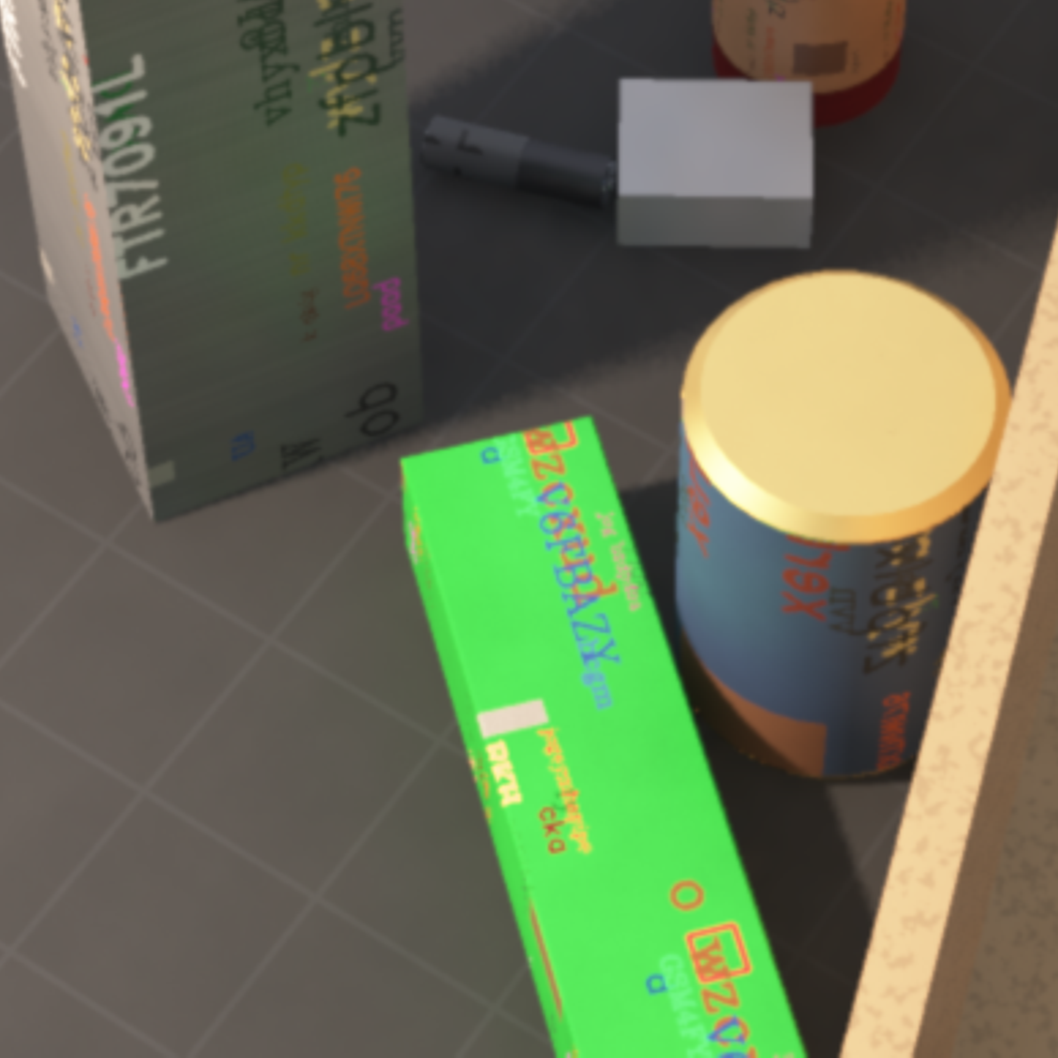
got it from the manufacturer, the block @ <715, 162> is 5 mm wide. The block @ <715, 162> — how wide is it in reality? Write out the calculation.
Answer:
5 mm can't be right, so I'll go by the picture.
Depth ≈ 108.5 cm
Endpoints: (620, 163), (811, 163)
Size in the image = 811 - 620 = 191 px
Focal length ≈ 4160 px
Physical size = depth · size in the image / focal length = 108.5 · 191 / 4160 = 5.0 cm
